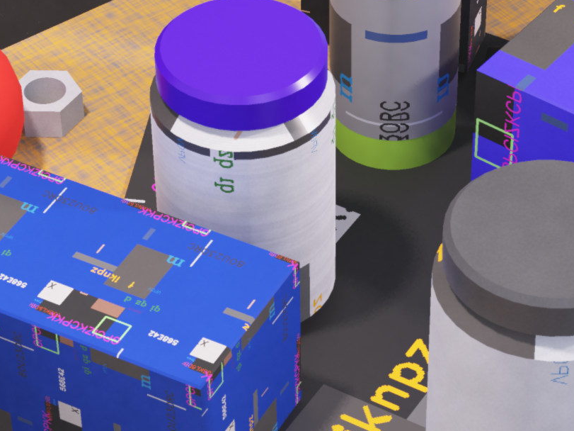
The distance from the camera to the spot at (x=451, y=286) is 0.679 m.
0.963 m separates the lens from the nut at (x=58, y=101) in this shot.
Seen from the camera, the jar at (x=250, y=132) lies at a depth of 0.814 m.
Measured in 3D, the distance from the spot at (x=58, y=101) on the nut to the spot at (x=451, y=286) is 0.311 m.
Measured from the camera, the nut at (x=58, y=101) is 0.963 m away.
